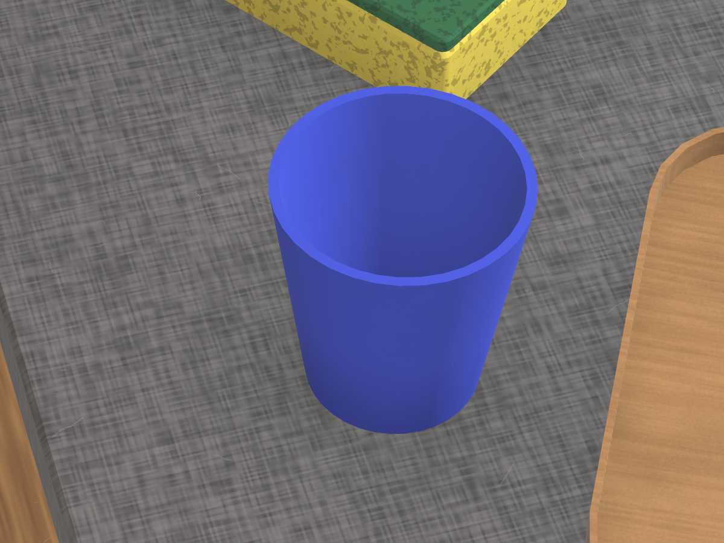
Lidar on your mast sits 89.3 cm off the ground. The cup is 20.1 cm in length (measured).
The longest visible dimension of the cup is 20.1 cm.
